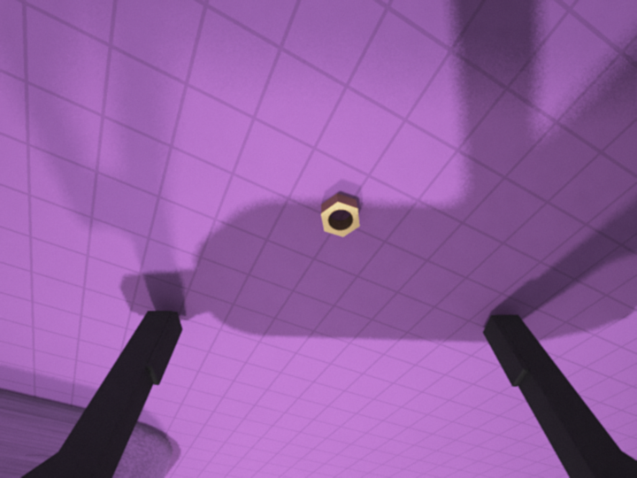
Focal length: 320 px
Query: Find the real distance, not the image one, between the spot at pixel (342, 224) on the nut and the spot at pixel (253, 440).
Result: 15 cm
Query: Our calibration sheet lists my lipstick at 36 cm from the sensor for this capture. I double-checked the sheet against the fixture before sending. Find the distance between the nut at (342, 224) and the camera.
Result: 9 cm
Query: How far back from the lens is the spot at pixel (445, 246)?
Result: 10 cm
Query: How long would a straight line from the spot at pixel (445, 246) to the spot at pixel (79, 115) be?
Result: 10 cm
